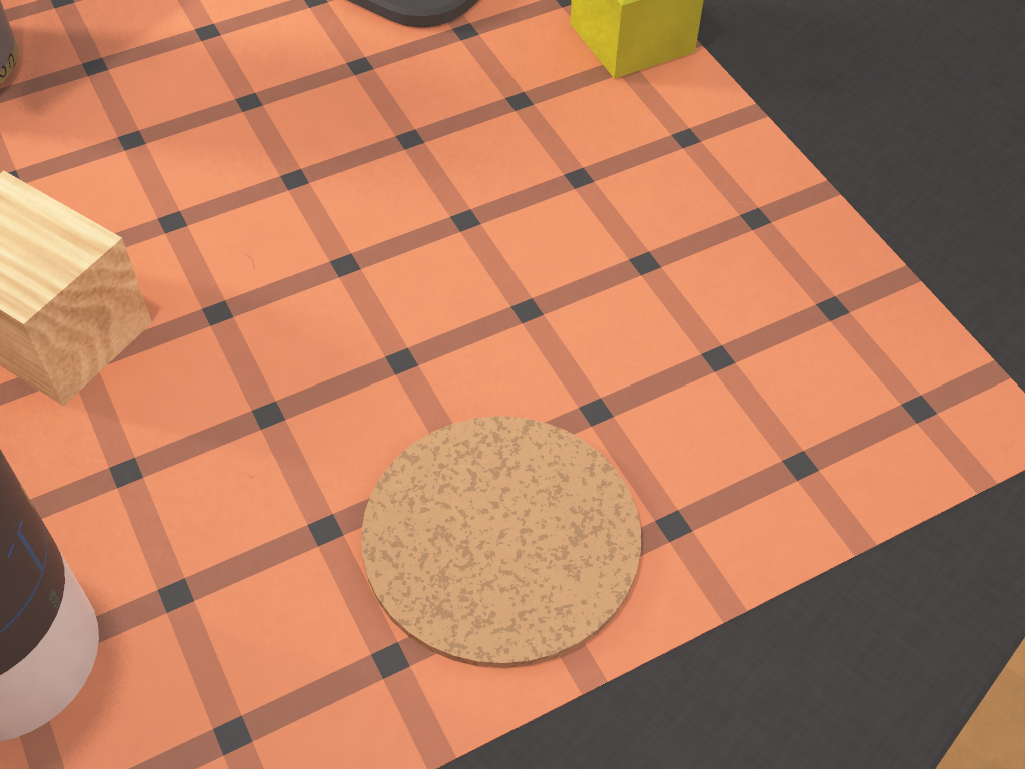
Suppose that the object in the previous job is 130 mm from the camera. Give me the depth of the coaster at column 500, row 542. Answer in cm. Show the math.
True size ≈ 9.3 cm
Edges: (362, 541), (640, 541)
Size in the image = 640 − 362 = 278 px
Focal length ≈ 1250 px
Distance from the camera = focal length × true size ÷ size in the image = 1250 × 9.3 ÷ 278 = 41.8 cm
